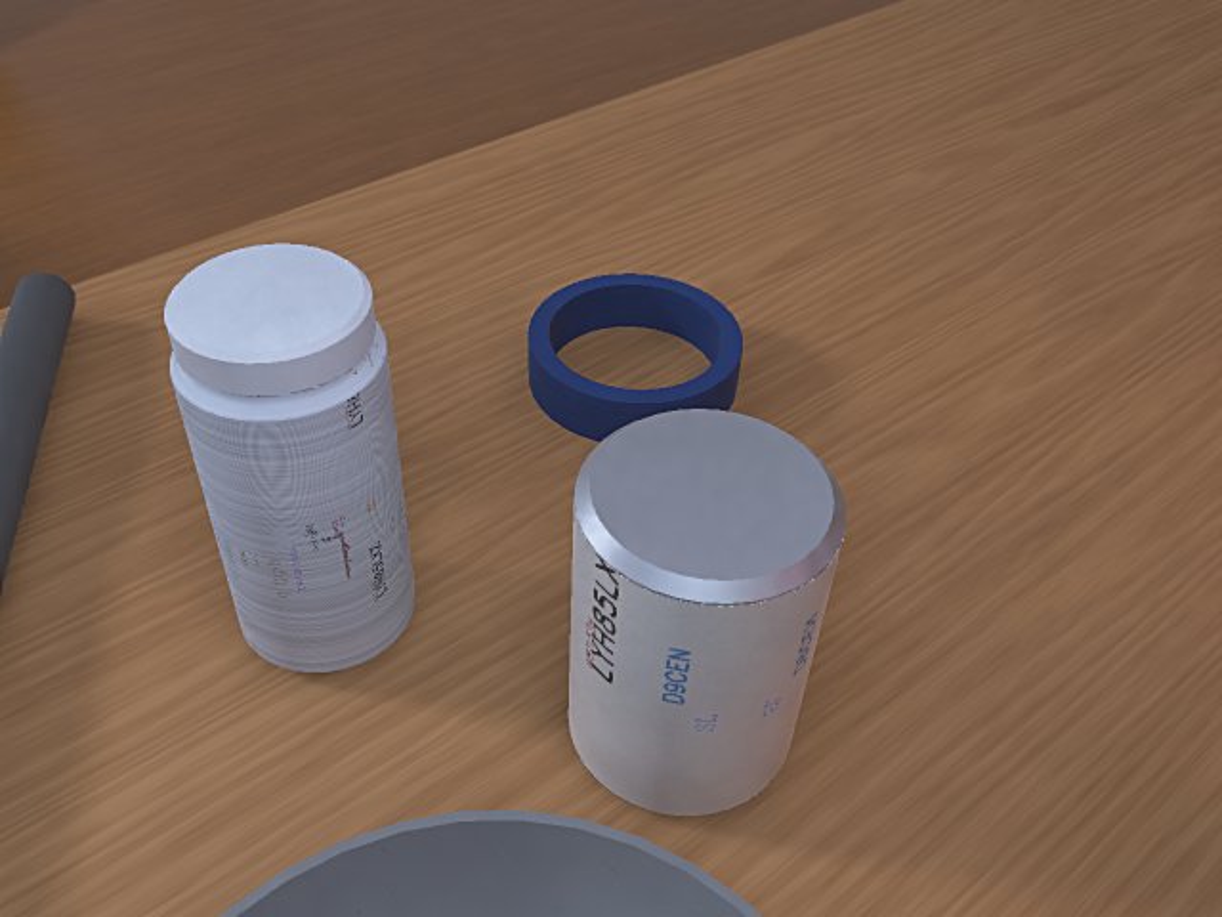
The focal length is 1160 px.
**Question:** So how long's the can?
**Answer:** Approx. 125 mm.

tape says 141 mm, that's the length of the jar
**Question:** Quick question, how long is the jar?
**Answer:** 141 mm.

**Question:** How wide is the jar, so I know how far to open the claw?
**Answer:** Approx. 59 mm.

